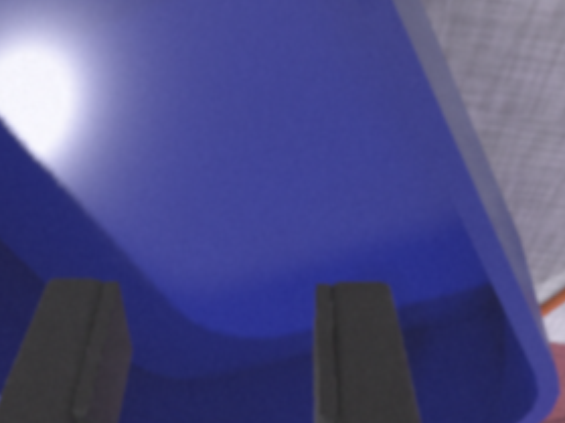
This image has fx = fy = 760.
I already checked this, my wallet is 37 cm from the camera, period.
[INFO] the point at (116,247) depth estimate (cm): 25
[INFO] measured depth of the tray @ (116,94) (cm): 20.4
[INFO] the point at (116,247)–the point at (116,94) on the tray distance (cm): 6.4
